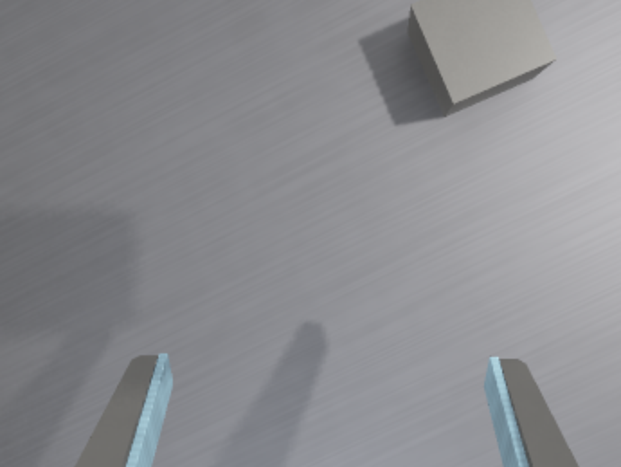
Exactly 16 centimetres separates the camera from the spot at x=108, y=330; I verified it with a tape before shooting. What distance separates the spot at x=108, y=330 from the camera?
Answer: 16 centimetres.
